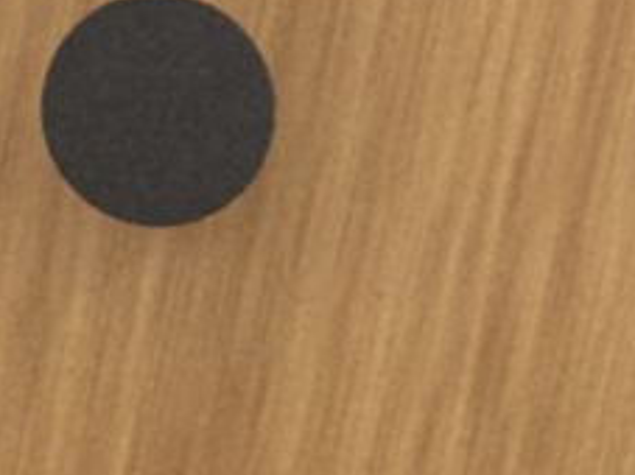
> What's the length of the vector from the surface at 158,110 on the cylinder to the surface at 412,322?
6.5 cm
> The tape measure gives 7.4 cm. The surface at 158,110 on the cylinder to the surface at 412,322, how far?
7.4 cm
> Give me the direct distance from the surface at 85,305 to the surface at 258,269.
2.8 cm
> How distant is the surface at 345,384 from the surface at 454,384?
1.8 cm
